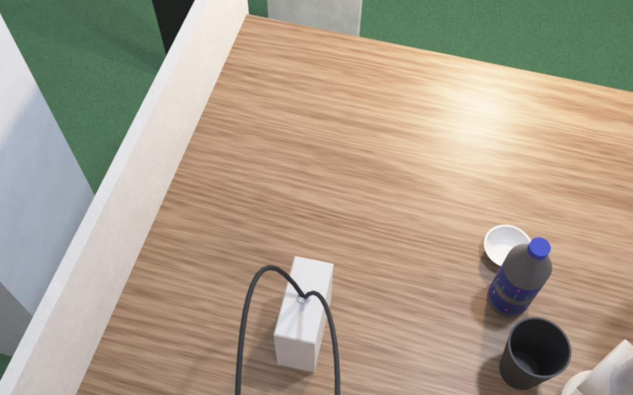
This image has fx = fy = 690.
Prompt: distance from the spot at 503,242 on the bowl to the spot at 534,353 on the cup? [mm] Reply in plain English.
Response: I'd say 202 millimeters.

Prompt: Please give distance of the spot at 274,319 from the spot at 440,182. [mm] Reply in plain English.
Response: About 393 millimeters apart.

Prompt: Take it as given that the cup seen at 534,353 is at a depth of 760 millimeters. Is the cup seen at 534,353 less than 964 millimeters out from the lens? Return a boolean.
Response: True

